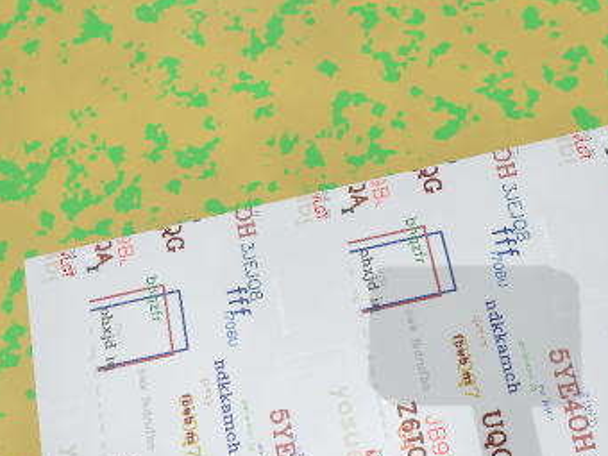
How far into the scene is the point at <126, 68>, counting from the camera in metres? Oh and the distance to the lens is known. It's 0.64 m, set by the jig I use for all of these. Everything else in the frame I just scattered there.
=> 0.64 m
